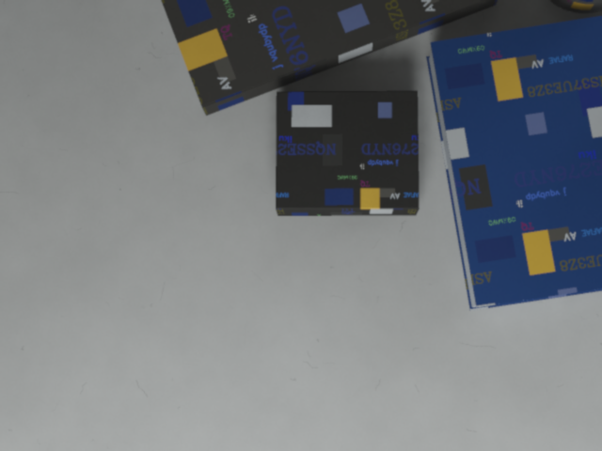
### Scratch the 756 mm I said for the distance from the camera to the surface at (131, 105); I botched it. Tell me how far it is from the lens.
Estimated at 720 mm.

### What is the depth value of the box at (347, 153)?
Roughly 681 mm.

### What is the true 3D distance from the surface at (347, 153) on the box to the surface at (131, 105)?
roughly 151 mm

